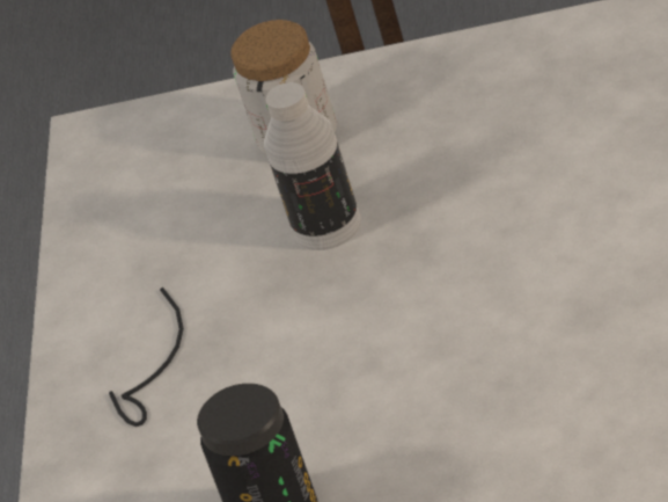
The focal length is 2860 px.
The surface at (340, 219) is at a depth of 2.2m.
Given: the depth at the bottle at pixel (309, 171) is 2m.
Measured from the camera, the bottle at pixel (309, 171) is 2m away.
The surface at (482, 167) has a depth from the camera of 2.1m.
